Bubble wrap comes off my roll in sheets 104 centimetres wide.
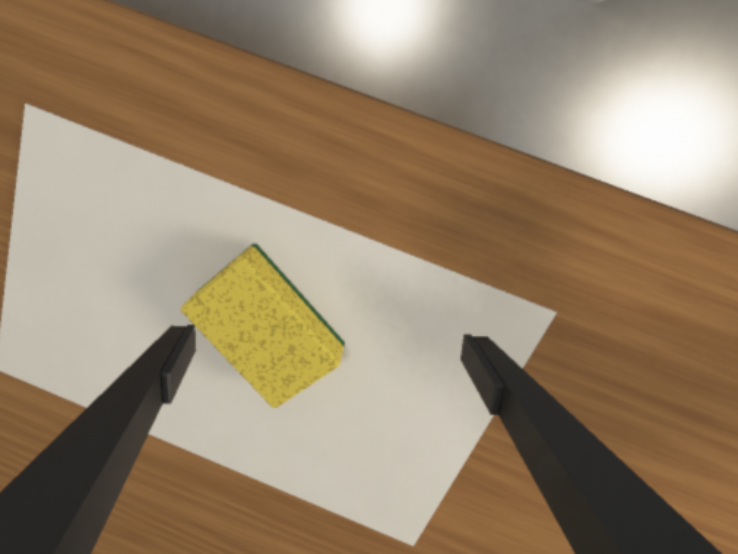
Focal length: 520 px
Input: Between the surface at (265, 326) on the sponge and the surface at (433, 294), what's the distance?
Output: 11 centimetres
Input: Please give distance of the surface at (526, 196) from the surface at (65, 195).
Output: 30.2 centimetres
